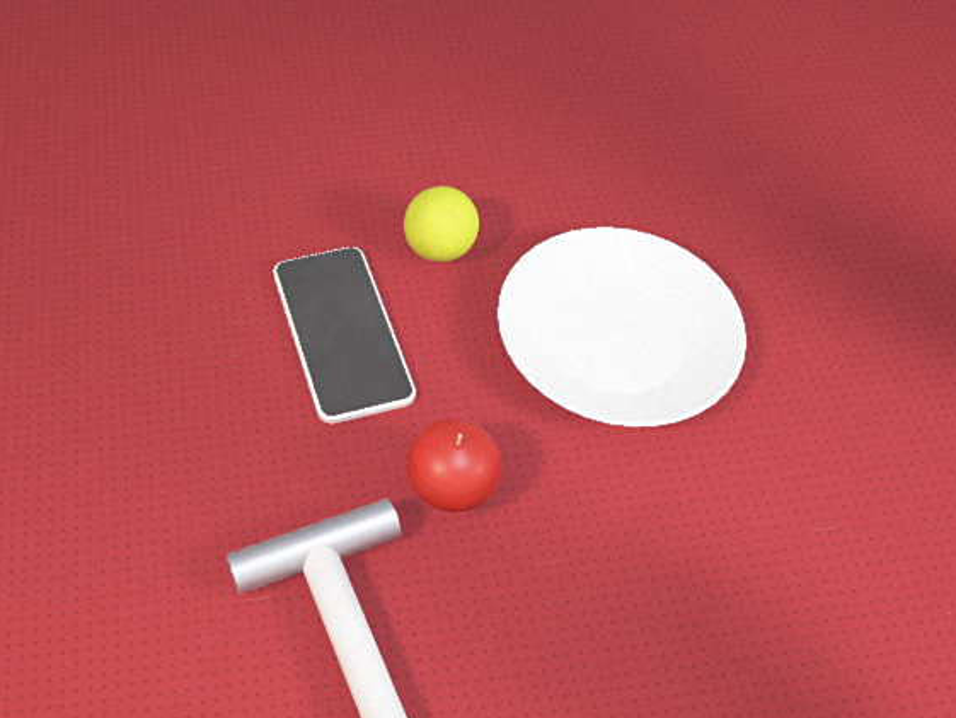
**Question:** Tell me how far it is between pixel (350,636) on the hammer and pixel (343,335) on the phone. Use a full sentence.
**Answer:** The straight-line distance between pixel (350,636) on the hammer and pixel (343,335) on the phone is 23.6 cm.

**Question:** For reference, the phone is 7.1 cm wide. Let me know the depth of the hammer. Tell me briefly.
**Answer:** The camera is separated from the hammer by 62.1 cm.

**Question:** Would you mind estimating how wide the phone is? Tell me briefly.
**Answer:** The width of the phone is 7.1 cm.

